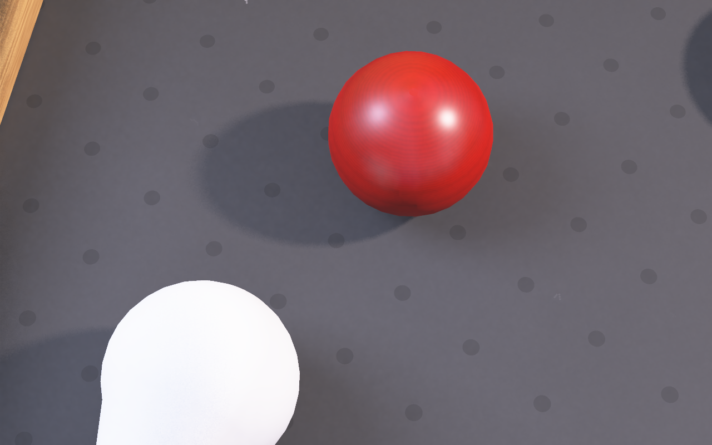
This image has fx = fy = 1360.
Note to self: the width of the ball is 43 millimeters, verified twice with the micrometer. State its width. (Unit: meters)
0.043m.
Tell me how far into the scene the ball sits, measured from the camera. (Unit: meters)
~0.341m.
